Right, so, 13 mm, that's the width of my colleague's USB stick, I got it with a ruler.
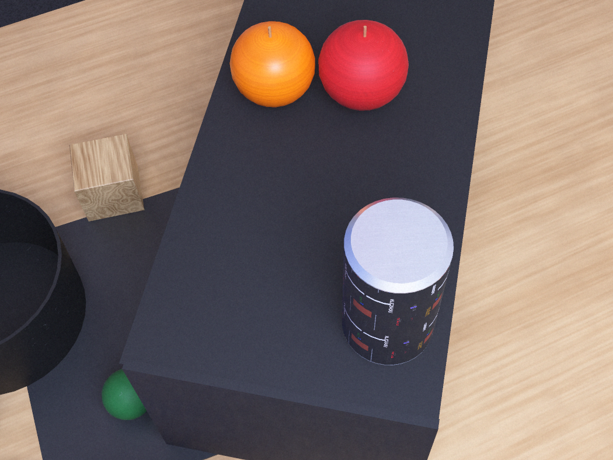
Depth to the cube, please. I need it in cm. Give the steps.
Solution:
Actual size ≈ 6.3 cm
Edges: (73, 184), (137, 171)
Size in the image = √((137 − 73)² + (184 − 171)²) = 65 px
Focal length ≈ 830 px
Distance from the camera = focal length × actual size ÷ size in the image = 830 × 6.3 ÷ 65 = 80.4 cm
